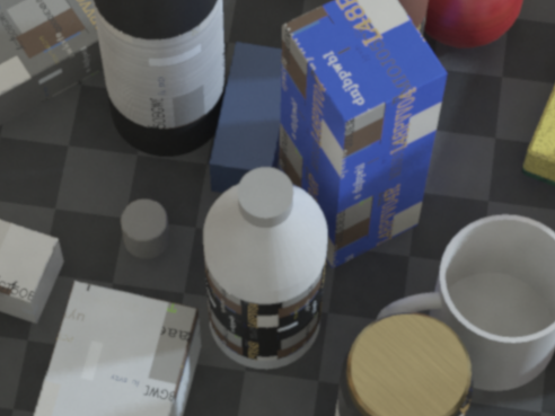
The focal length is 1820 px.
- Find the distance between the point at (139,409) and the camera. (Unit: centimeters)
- Around 104.1 centimetres.
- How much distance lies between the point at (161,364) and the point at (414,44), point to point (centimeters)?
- 23.7 centimetres
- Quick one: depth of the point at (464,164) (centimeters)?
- Maybe 118.2 centimetres.
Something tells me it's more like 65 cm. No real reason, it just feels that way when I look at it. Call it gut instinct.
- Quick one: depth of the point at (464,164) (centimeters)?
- 118.2 centimetres from the camera.
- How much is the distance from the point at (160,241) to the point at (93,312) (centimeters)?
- About 8.9 centimetres, straight-line.
